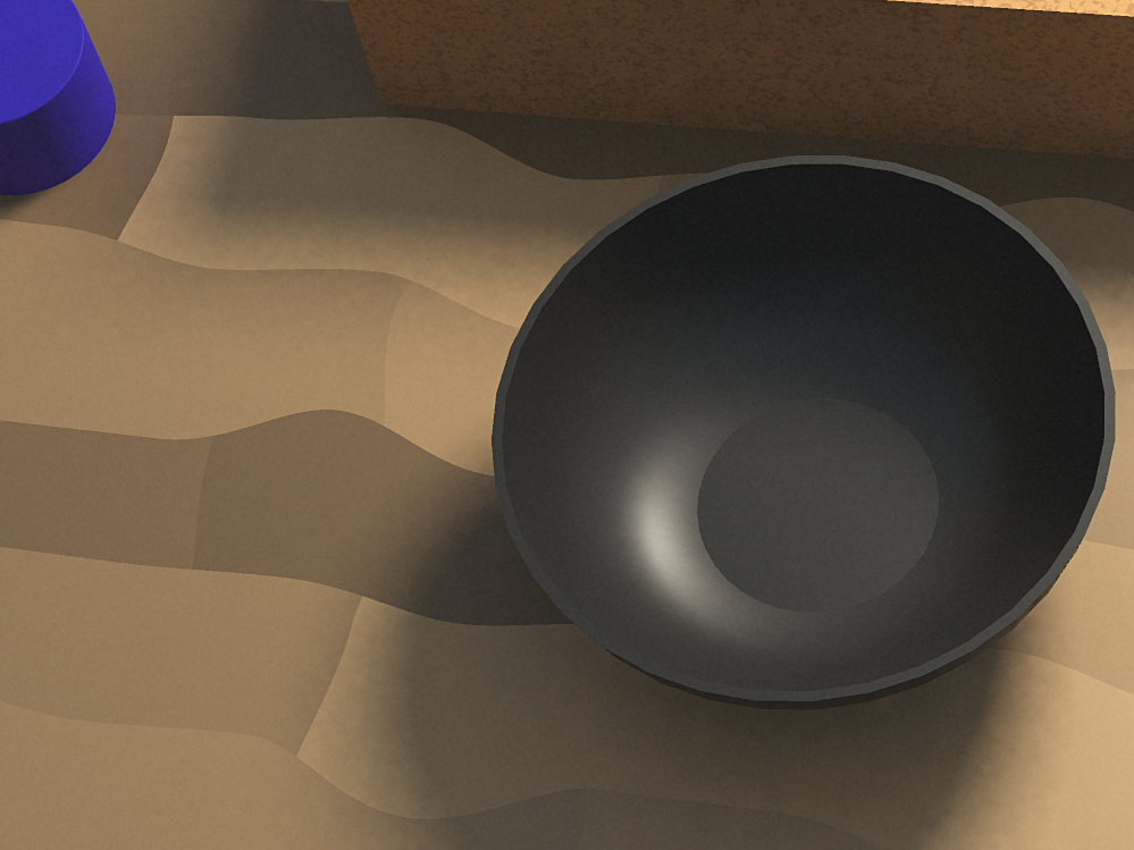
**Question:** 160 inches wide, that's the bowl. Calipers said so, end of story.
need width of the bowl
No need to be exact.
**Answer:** 160 inches can't be right. It looks like about 7 inches.

